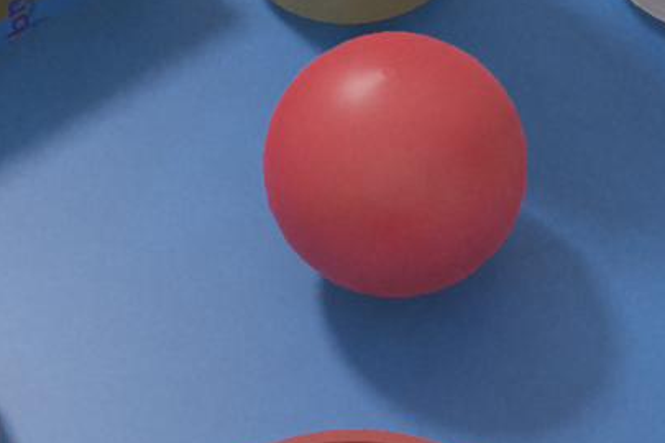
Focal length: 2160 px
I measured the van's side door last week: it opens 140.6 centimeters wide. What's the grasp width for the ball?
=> 6.5 centimeters
